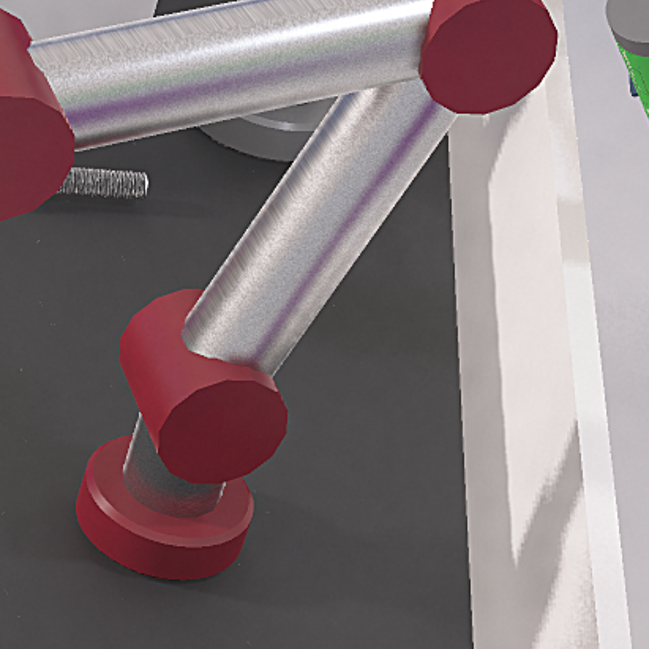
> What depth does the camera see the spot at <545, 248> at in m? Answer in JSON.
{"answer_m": 2.42}
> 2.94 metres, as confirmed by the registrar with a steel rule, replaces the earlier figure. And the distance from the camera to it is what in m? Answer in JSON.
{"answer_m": 2.94}
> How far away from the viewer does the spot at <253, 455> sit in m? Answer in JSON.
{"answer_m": 2.59}
